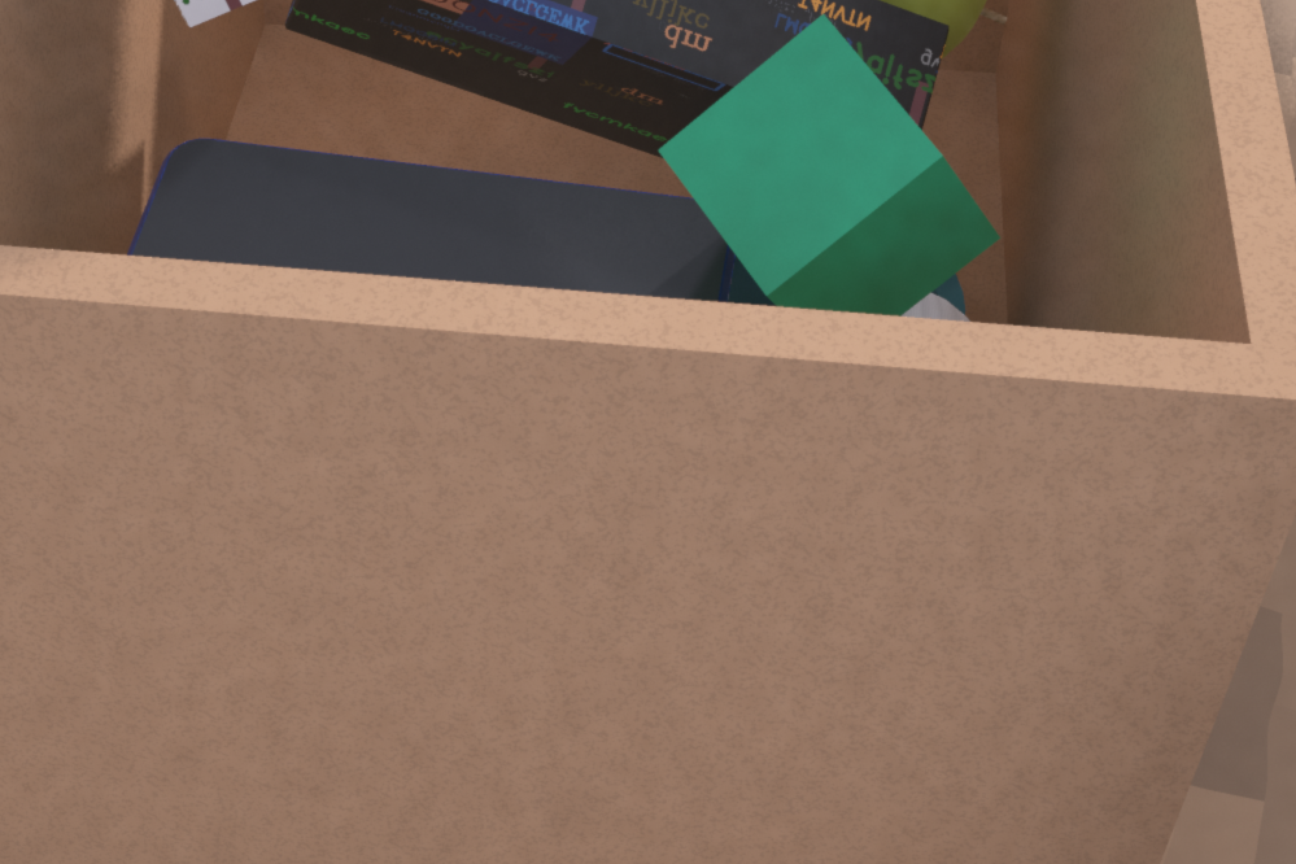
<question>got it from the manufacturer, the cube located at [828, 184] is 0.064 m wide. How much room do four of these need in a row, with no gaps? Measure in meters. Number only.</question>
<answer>0.256</answer>
